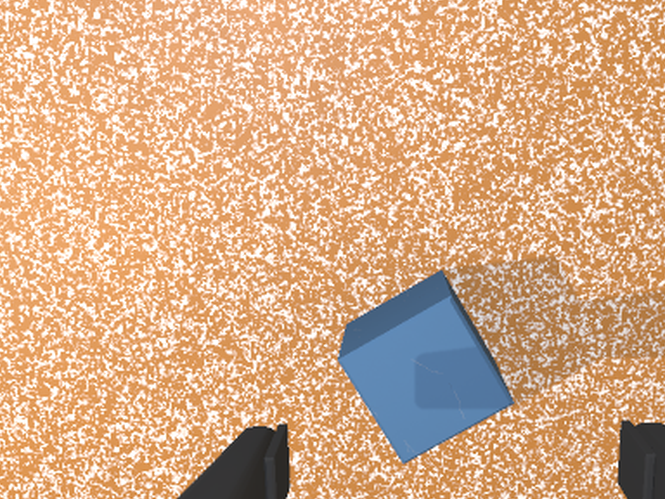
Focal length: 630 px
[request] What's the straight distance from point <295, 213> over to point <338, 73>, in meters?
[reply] 0.044m
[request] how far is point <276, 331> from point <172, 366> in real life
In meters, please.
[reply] 0.035m
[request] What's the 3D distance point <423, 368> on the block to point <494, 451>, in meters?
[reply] 0.06m
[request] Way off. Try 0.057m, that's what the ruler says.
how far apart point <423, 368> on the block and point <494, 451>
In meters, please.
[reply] 0.057m
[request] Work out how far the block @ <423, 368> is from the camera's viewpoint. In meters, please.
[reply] 0.158m
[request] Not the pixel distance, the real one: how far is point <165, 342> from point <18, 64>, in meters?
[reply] 0.088m
